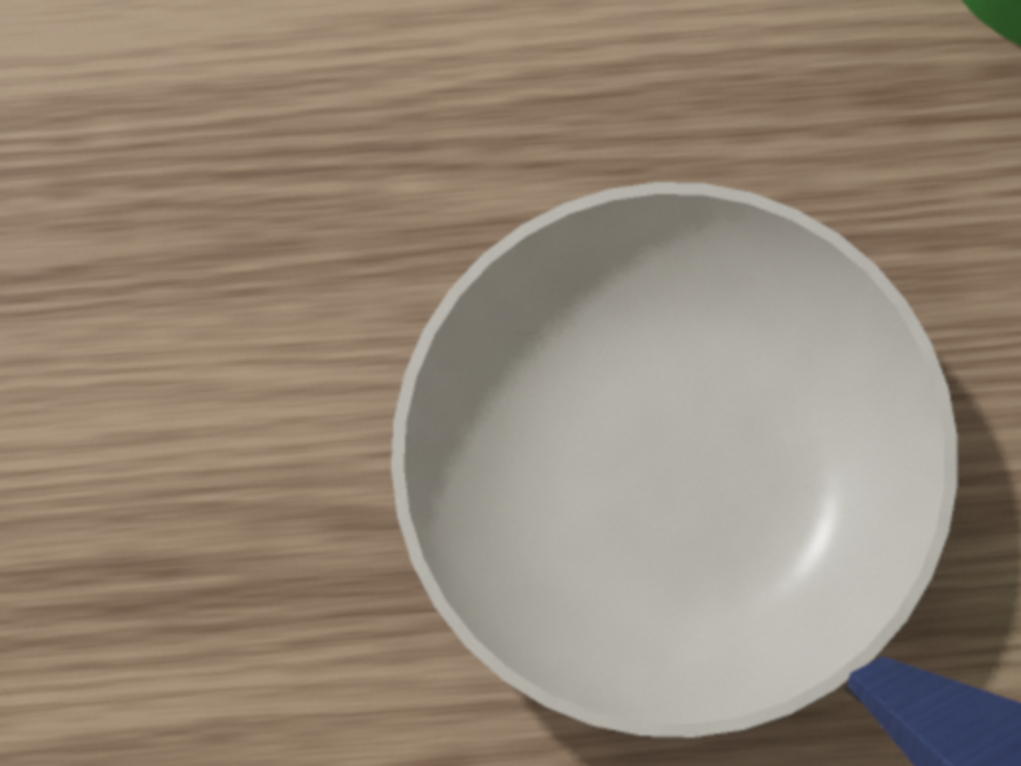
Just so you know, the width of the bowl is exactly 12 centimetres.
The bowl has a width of 12 centimetres.
